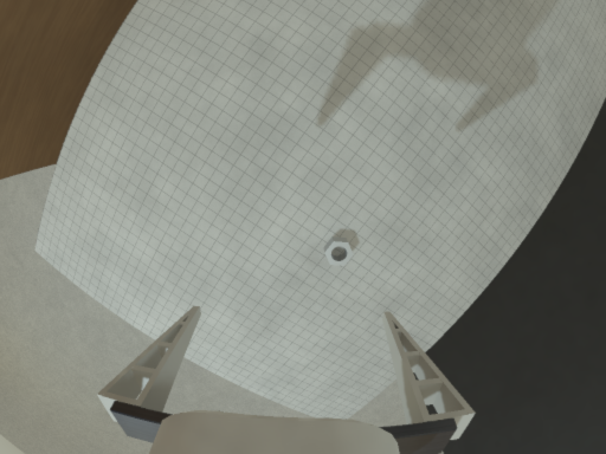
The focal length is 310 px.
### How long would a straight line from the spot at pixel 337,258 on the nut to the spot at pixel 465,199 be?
155 millimetres

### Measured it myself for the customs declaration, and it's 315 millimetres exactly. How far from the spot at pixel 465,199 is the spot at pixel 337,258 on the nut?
315 millimetres

